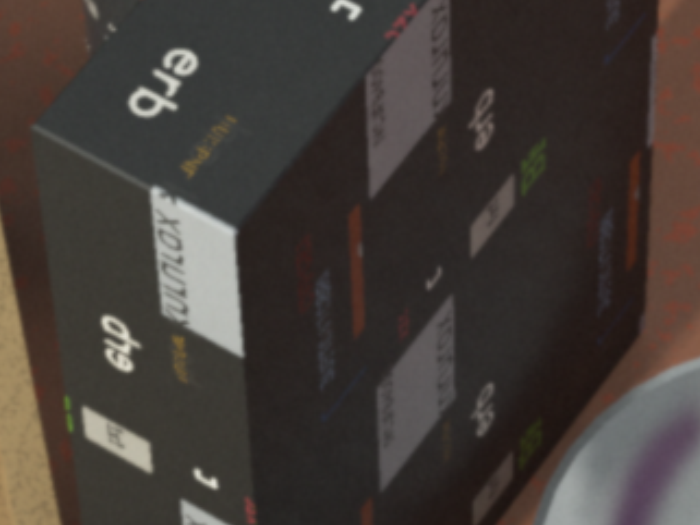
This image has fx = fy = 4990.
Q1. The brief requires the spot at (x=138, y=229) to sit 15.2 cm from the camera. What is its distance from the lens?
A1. About 115.1 cm from the camera.

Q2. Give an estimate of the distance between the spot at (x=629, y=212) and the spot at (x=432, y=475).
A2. 9.9 cm

